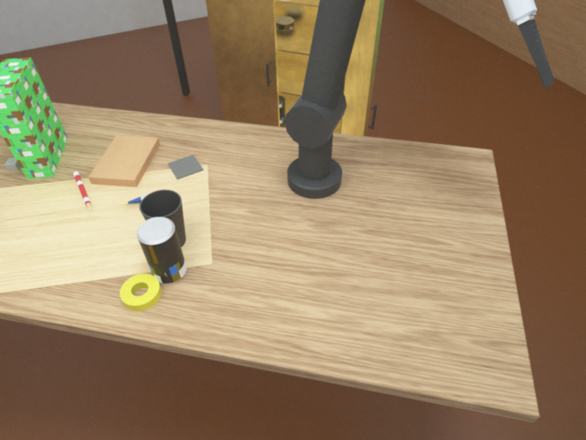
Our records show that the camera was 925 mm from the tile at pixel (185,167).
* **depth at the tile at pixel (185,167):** 925 mm
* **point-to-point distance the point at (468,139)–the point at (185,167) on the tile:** 1568 mm
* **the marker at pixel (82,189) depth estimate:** 868 mm
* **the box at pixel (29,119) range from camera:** 838 mm
